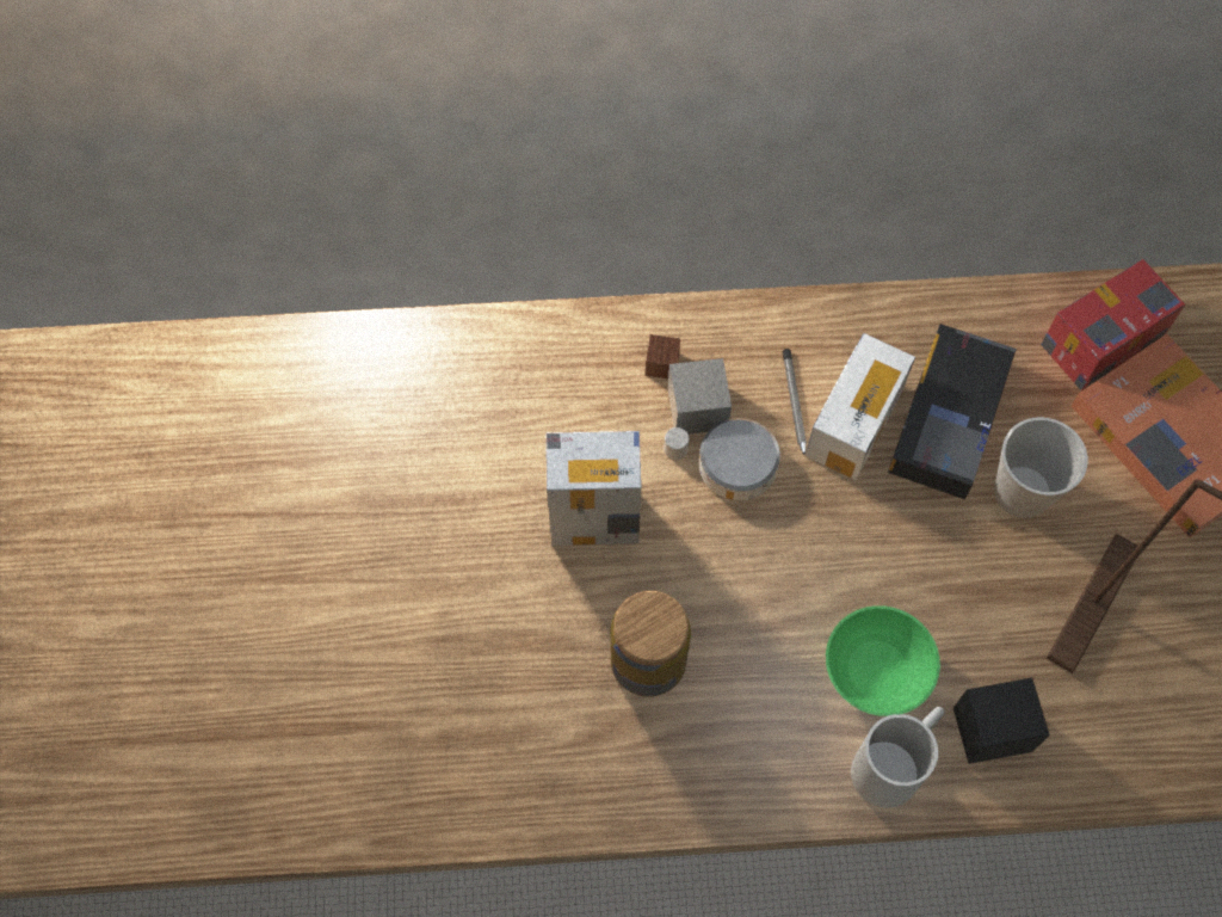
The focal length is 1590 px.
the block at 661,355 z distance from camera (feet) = 5.7
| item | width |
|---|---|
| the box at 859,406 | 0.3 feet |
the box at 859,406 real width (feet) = 0.3
